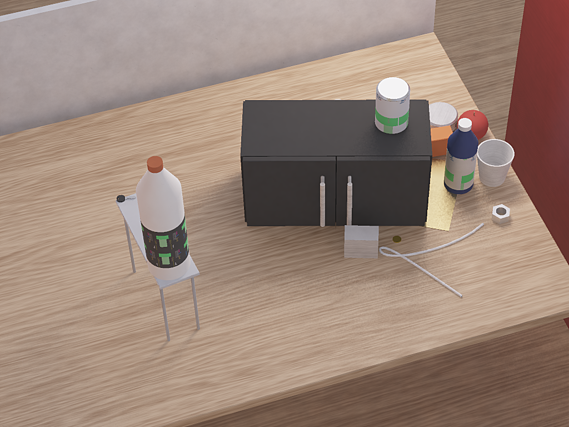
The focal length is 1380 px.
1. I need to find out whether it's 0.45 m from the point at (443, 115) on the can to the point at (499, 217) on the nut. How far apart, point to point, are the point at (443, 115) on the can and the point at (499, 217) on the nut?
0.33 m
